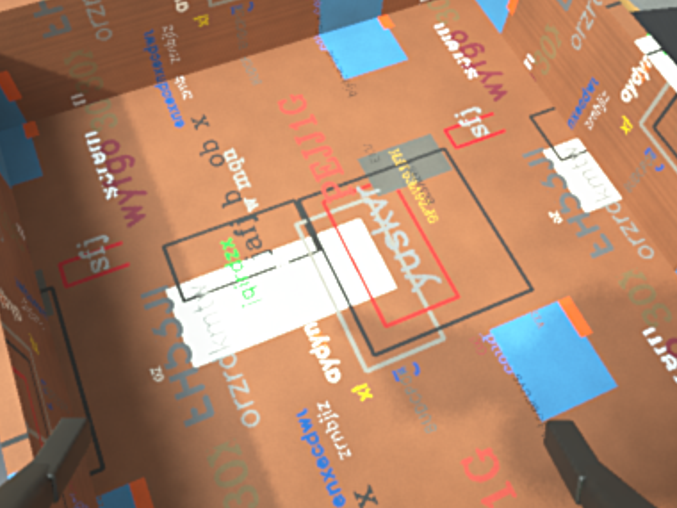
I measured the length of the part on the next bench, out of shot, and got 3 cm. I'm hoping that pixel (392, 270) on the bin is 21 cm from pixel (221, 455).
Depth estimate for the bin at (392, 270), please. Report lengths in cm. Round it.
28 cm

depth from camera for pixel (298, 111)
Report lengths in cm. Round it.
31 cm

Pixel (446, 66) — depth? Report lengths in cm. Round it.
33 cm

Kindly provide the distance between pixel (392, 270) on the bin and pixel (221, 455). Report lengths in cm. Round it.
10 cm

